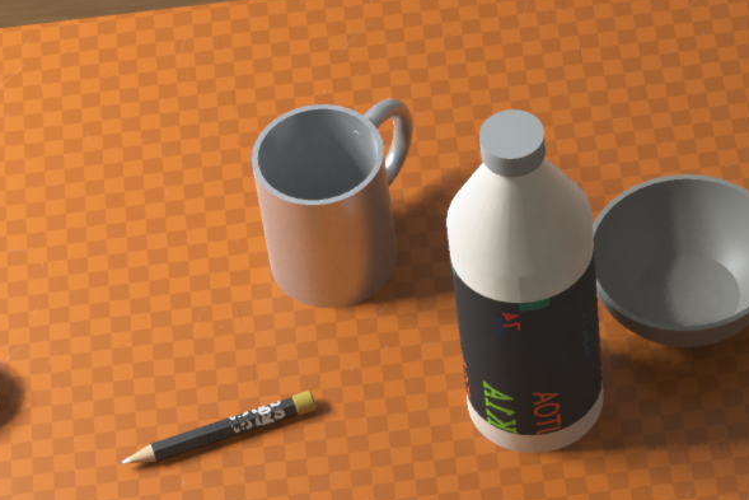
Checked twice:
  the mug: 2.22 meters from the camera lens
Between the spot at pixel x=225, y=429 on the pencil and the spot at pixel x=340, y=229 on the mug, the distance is 0.15 meters.
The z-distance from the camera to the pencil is 2.21 meters.
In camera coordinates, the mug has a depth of 2.22 meters.
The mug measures 0.08 meters across.
